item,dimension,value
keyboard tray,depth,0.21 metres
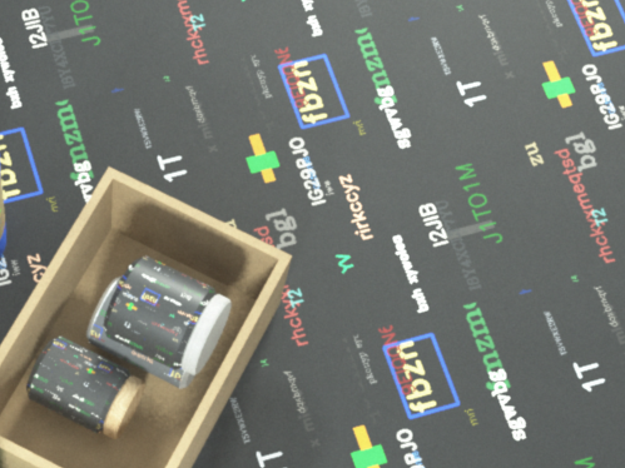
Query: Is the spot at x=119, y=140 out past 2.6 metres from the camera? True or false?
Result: false
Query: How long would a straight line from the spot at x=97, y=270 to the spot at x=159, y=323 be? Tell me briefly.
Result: It's about 0.2 metres.
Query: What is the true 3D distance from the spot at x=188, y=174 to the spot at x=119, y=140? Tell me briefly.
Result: It's about 0.08 metres.
